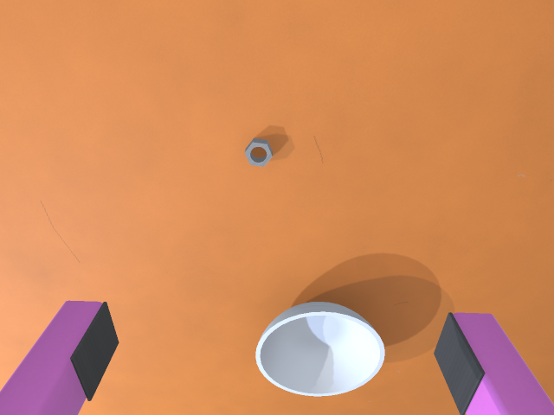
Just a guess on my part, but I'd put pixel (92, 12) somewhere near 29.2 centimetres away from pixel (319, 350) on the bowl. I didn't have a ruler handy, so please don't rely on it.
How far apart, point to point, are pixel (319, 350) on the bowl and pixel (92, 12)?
Approximately 25.1 centimetres.
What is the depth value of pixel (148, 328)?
Approximately 26.1 centimetres.
